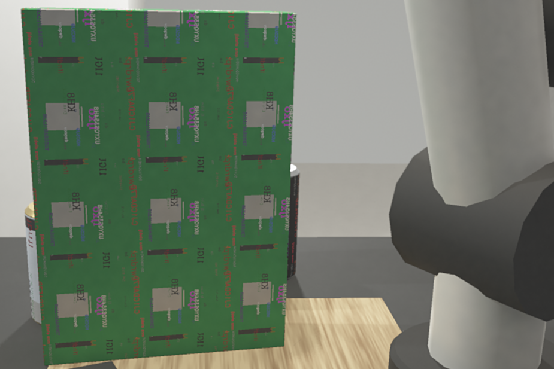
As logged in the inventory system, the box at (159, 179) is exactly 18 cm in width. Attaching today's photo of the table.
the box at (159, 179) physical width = 18 cm
